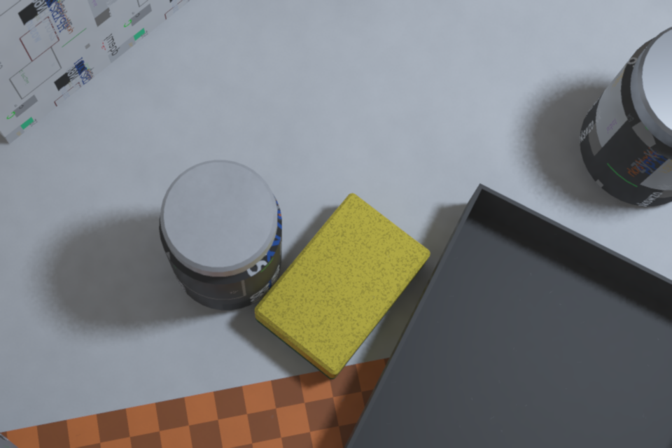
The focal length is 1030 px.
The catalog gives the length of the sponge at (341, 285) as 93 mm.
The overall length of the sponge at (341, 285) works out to 93 mm.
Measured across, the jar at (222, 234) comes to 63 mm.
